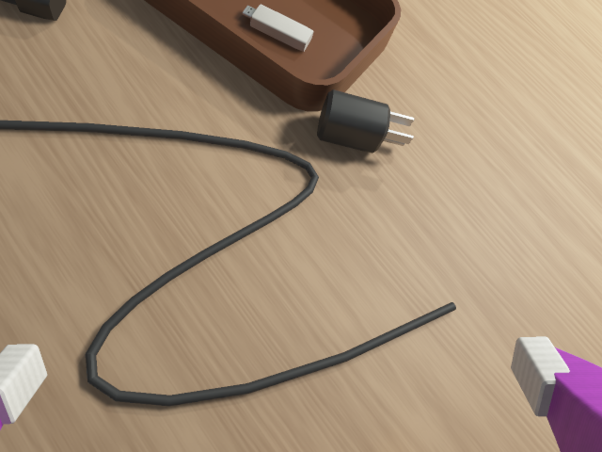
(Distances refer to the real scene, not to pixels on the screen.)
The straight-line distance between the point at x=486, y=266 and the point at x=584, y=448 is 190 millimeters.
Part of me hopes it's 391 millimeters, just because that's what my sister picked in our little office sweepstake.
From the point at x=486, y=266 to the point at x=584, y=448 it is 190 millimeters.
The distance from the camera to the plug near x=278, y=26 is 294 millimeters.
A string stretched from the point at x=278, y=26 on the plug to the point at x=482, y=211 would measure 165 millimeters.
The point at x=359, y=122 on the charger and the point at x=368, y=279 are 83 millimeters apart.
